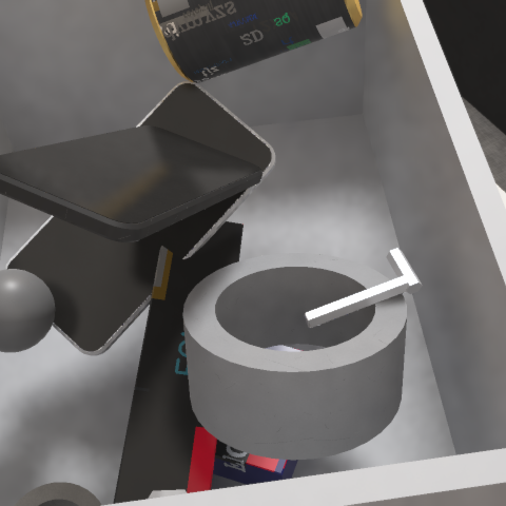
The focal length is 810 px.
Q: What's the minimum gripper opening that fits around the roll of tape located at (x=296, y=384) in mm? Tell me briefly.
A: The roll of tape located at (x=296, y=384): about 99 millimetres.
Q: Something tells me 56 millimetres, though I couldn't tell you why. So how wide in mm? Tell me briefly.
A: I'd say 99 millimetres.
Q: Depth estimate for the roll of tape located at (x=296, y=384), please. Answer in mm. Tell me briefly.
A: It's about 343 millimetres away.
